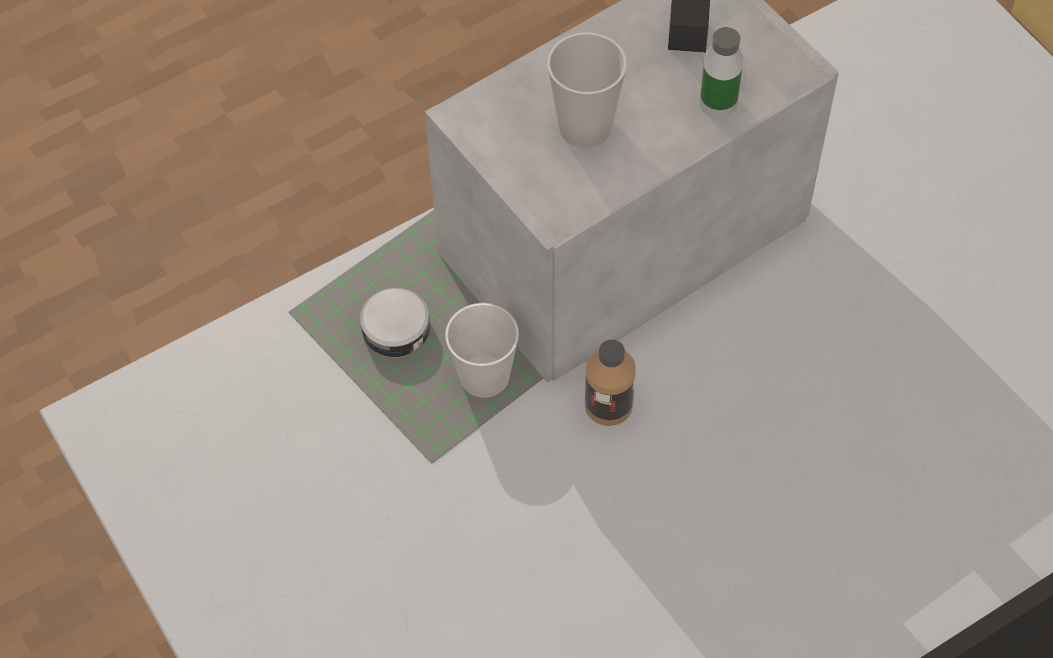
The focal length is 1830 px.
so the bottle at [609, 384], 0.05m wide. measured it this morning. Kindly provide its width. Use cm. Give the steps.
True size: about 5.0 cm (as stated)
There's nothing to calculate: the width is 5.0 cm.
